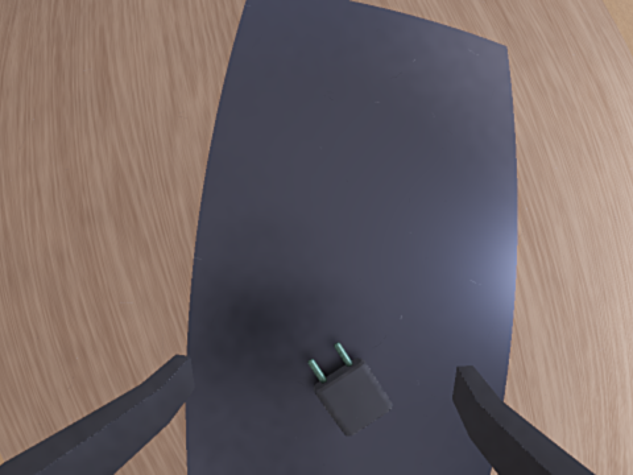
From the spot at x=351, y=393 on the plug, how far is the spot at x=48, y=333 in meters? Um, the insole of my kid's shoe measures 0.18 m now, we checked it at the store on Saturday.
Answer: 0.207 m
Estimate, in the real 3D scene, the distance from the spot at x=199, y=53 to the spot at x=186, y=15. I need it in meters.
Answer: 0.041 m
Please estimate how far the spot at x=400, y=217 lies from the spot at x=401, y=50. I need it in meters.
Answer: 0.132 m
